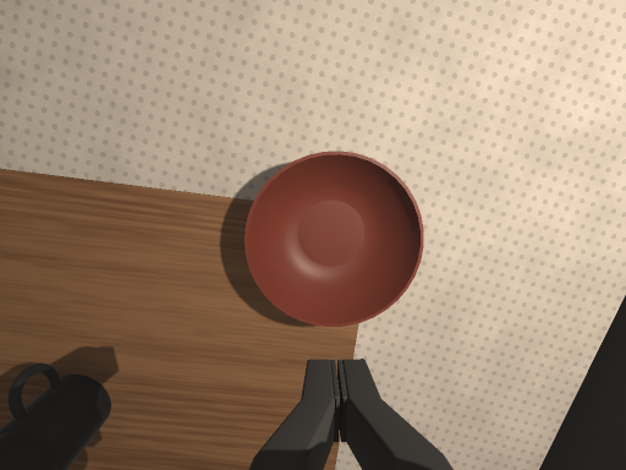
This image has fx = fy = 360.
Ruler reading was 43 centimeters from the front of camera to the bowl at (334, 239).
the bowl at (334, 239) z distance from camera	43 centimeters
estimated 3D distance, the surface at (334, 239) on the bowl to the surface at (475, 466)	38.9 centimeters
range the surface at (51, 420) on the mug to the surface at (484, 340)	52 centimeters
